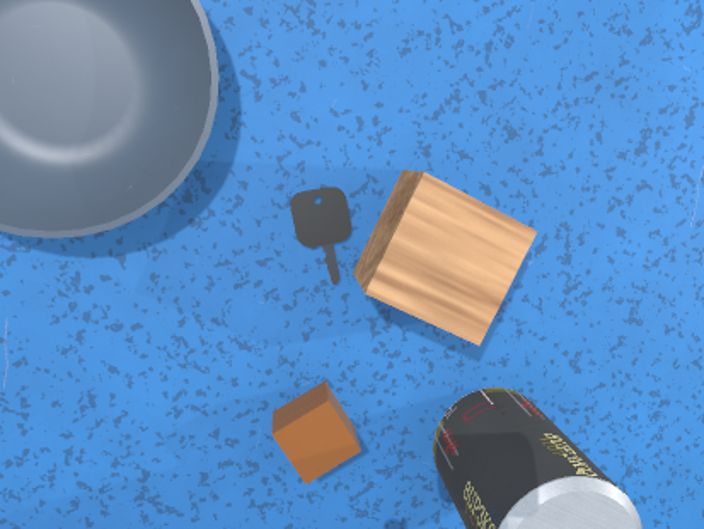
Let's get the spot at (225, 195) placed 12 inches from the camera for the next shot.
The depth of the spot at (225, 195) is 14 inches.
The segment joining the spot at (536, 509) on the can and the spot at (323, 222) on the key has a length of 6.8 inches.
